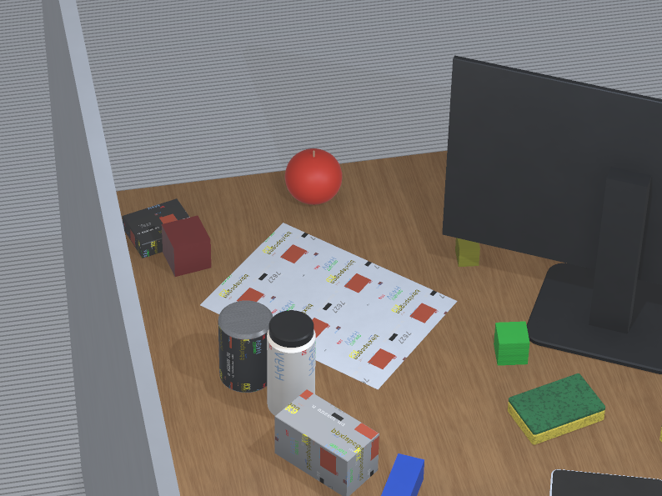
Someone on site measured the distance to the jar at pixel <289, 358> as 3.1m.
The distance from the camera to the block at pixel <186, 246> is 3.36m.
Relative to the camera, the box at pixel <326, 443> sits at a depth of 3.06m.
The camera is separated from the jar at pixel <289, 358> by 3.1m.
